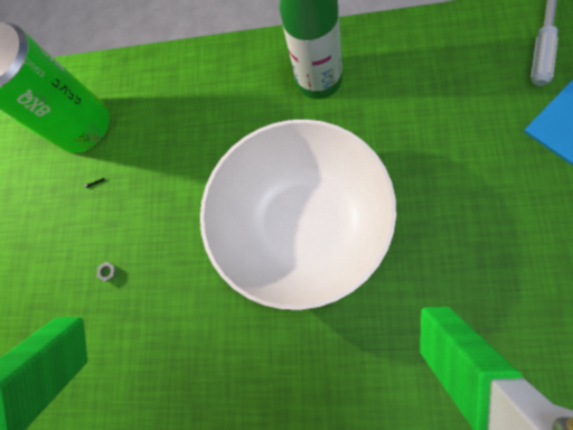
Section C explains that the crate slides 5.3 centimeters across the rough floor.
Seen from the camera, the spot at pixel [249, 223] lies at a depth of 37.1 centimeters.
